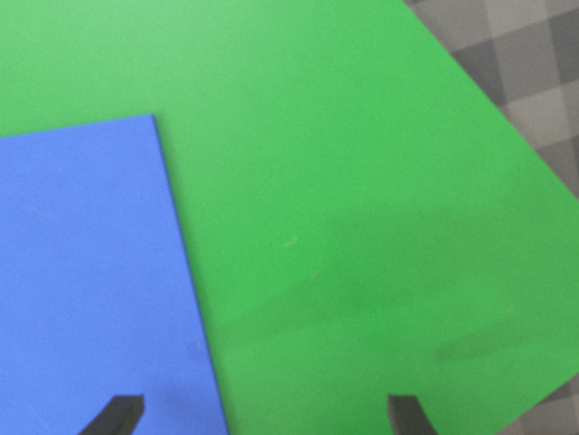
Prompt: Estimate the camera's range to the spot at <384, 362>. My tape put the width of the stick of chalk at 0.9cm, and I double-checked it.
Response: The spot at <384, 362> sits about 12cm away.

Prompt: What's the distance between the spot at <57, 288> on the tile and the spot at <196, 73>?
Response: Approximately 6.7cm.

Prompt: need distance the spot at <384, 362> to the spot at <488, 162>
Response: Around 6cm, point to point.

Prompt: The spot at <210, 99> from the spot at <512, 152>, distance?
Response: Somewhere around 7.4cm.

